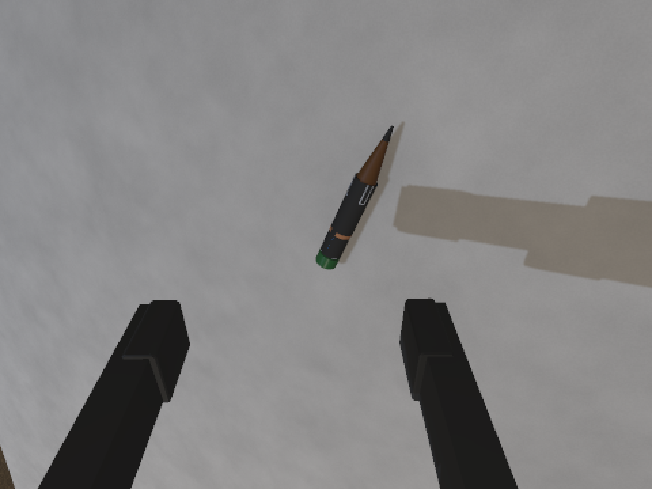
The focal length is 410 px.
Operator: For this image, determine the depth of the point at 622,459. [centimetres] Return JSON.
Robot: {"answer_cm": 20.7}
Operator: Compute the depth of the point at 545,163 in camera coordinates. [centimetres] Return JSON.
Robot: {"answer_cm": 17.4}
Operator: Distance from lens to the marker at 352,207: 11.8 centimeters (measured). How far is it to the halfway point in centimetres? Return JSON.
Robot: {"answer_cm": 5.9}
